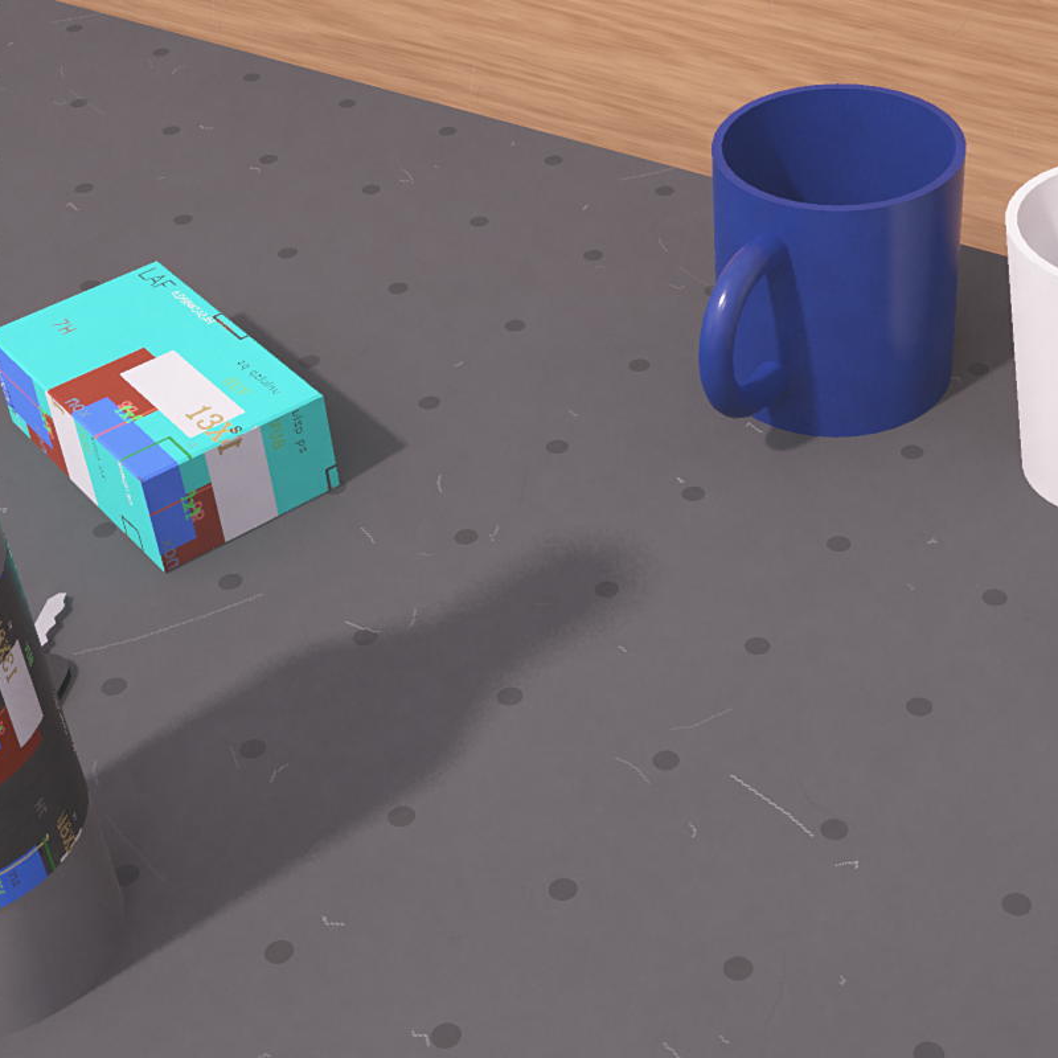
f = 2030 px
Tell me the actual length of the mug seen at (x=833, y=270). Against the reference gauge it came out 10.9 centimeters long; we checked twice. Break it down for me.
True size ≈ 10.9 cm (given)
Answer: 10.9 cm
